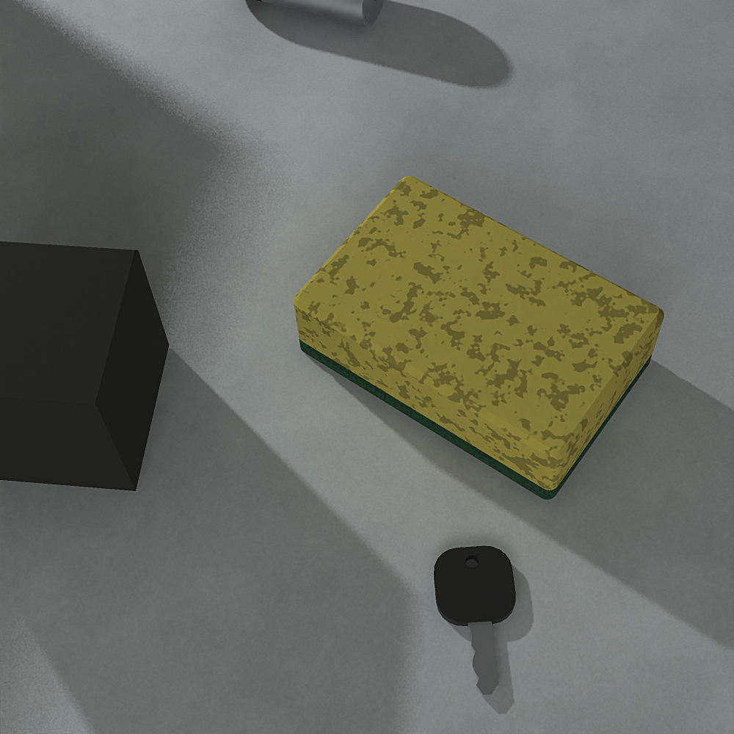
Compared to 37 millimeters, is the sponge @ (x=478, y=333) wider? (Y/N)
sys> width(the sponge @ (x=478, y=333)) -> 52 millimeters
Y
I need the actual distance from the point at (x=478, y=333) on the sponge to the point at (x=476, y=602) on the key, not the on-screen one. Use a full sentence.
The straight-line distance between the point at (x=478, y=333) on the sponge and the point at (x=476, y=602) on the key is 61 millimeters.
